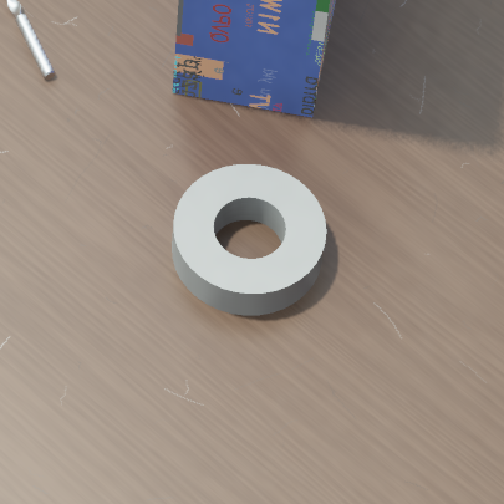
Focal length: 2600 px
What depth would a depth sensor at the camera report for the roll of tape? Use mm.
Estimated at 1138 millimetres.
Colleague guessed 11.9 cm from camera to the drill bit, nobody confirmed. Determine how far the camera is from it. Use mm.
Maybe 1231 millimetres.
